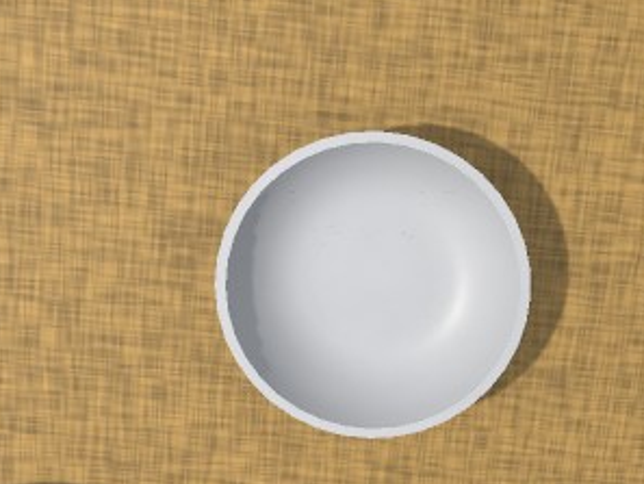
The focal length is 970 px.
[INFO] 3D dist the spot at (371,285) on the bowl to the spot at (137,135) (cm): 8.2
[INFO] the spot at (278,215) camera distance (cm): 29
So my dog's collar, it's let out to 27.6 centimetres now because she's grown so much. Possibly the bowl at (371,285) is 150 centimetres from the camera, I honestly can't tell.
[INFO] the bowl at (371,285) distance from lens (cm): 29.8
